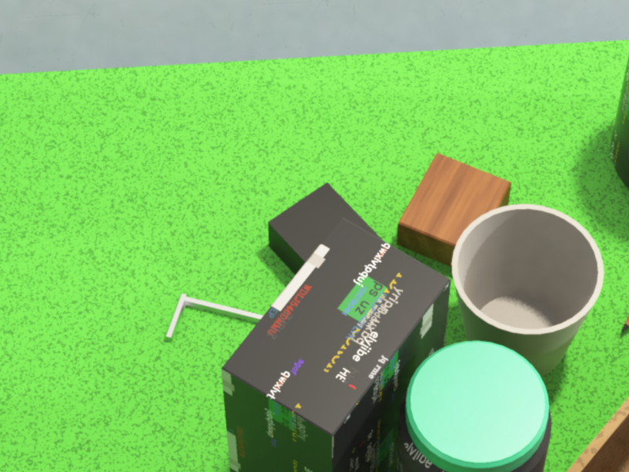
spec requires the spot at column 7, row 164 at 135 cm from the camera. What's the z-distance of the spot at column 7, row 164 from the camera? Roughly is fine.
124 cm.

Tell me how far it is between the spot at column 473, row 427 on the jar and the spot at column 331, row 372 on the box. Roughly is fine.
7 cm.

